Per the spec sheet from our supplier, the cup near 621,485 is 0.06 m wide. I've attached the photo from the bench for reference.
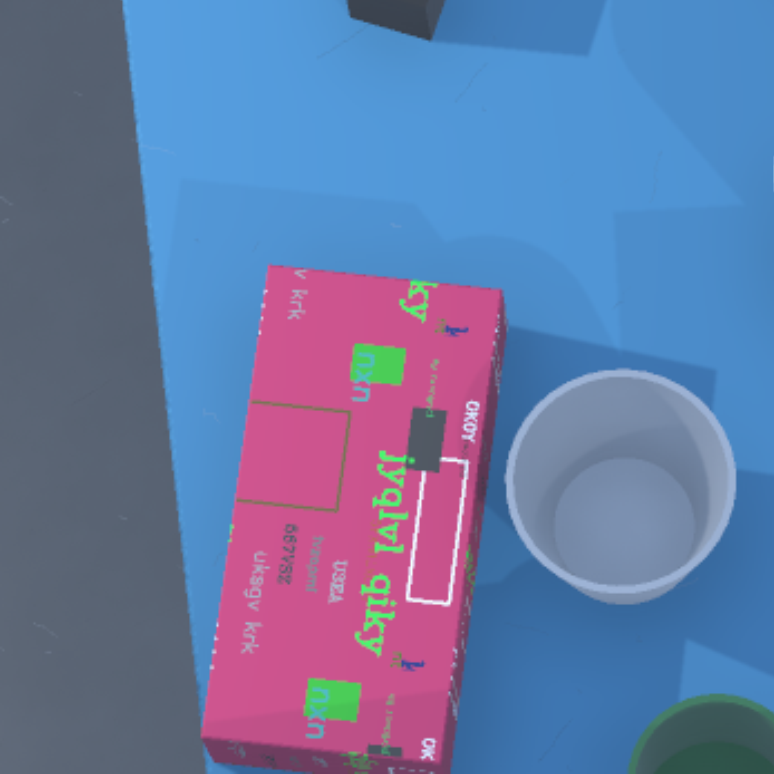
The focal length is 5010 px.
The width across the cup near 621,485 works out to 0.06 m.
